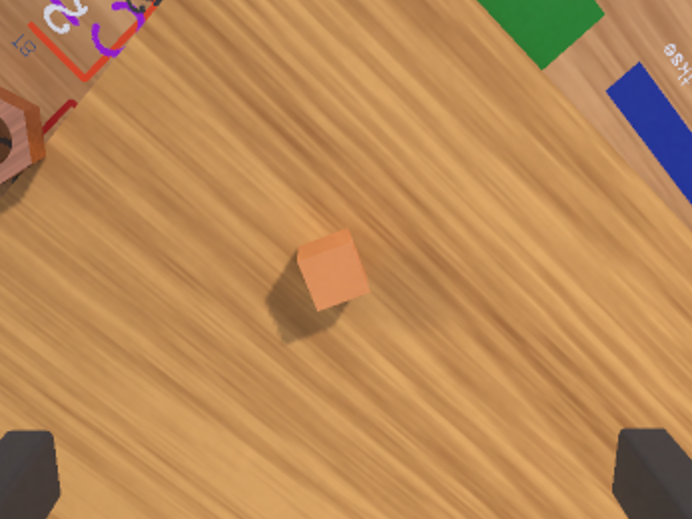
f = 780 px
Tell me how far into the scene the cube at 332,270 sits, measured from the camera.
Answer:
The cube at 332,270 sits 23.7 cm from the camera.
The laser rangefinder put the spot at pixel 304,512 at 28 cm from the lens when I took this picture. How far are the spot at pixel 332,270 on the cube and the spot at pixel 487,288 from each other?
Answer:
A string stretched from the spot at pixel 332,270 on the cube to the spot at pixel 487,288 would measure 5.6 cm.
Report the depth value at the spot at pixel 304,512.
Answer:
The z-distance from the camera to the spot at pixel 304,512 is 28 cm.
